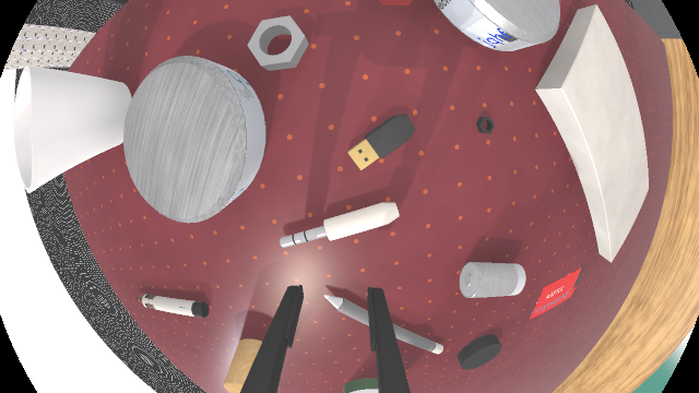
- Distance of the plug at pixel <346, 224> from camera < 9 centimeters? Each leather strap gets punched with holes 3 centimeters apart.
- No
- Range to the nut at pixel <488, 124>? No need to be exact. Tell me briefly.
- The nut at pixel <488, 124> sits 12 centimeters from the camera.
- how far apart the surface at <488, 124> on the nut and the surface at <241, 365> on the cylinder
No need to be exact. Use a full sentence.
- The distance from the surface at <488, 124> on the nut to the surface at <241, 365> on the cylinder is 26 centimeters.
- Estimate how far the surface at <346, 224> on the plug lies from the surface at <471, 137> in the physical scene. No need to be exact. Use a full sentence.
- The Euclidean distance from the surface at <346, 224> on the plug to the surface at <471, 137> measures 9 centimeters.
